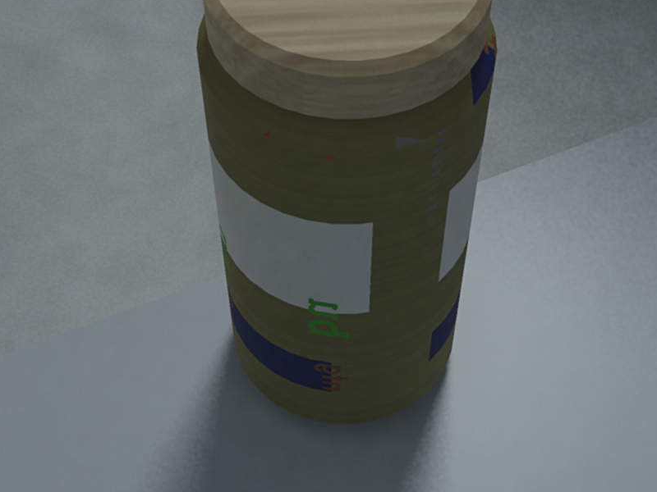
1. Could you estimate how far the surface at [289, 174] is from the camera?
about 0.232 m
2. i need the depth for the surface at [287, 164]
about 0.23 m
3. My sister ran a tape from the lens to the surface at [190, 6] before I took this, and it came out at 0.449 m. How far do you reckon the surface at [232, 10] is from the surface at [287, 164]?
about 0.034 m
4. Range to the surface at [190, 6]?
0.449 m
